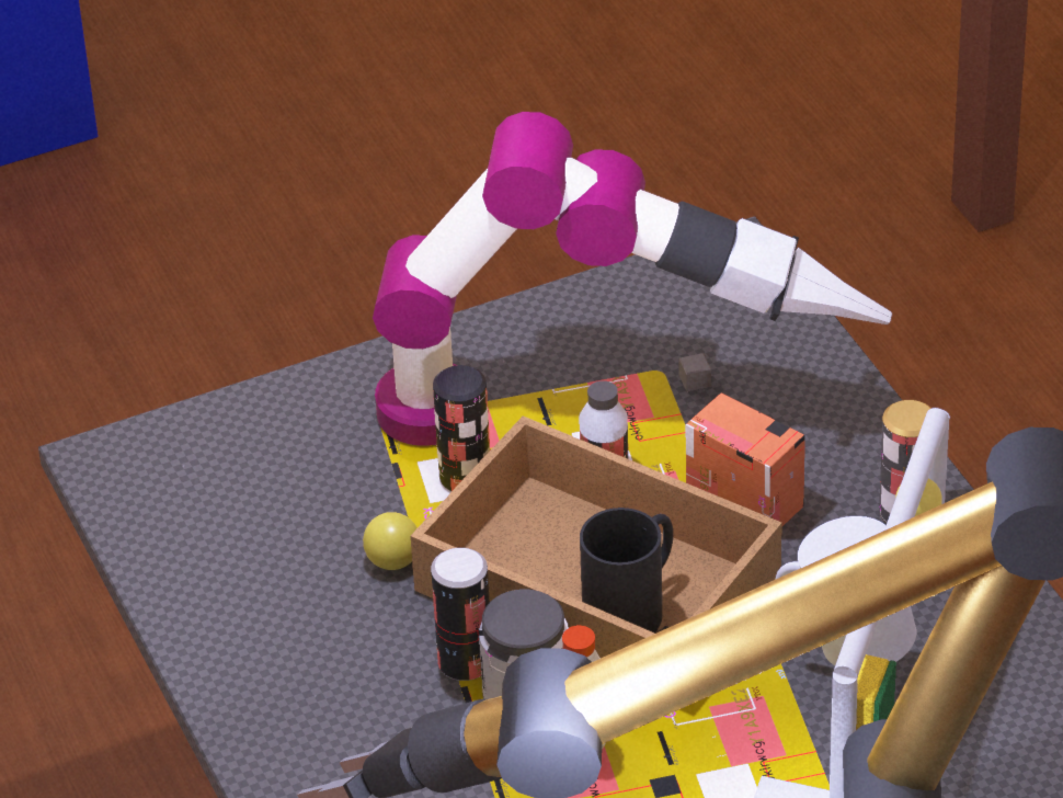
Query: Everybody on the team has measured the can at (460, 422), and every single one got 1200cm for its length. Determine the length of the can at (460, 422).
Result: It looks closer to 12cm, so I'd double-check that 1200cm.
